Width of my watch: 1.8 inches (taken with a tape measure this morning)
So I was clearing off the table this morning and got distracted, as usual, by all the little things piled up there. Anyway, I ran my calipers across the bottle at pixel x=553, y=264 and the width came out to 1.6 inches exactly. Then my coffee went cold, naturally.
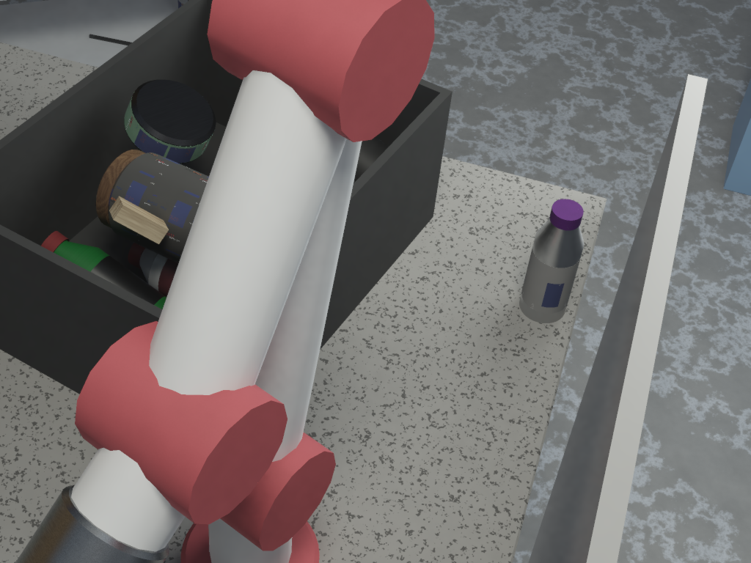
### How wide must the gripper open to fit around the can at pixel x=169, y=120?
about 2.9 inches

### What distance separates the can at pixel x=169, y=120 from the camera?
about 39.3 inches

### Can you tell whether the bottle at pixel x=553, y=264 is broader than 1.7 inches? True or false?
false

